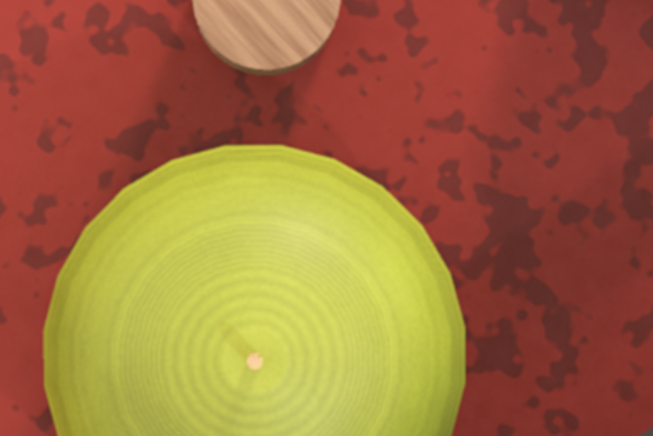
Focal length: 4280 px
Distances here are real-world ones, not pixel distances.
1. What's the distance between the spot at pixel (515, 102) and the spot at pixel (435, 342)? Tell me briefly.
About 7.2 centimeters, straight-line.
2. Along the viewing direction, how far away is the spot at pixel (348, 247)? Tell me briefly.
About 73.2 centimeters.
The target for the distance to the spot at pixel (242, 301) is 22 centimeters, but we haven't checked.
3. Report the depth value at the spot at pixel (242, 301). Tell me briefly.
Roughly 72.5 centimeters.
